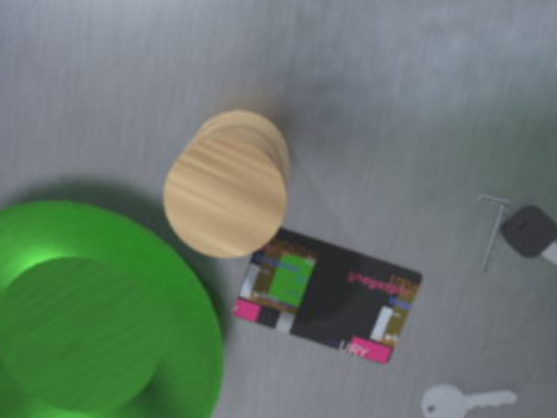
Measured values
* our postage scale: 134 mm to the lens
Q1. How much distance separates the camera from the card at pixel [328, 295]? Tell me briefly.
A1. 405 mm.

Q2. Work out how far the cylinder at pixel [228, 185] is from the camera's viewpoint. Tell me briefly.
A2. 313 mm from the camera.

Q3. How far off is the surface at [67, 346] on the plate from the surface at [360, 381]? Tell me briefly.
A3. About 158 mm.

